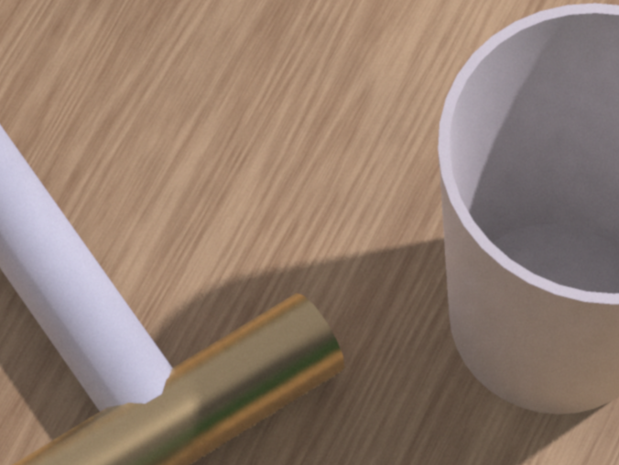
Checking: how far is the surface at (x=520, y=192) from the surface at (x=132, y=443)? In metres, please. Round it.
0.14
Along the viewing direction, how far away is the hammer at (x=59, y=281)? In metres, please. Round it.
0.98
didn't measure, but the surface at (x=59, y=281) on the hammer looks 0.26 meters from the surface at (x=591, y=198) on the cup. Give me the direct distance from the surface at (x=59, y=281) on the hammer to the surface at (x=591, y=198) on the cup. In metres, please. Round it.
0.16
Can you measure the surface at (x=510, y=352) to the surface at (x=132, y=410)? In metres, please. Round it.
0.11
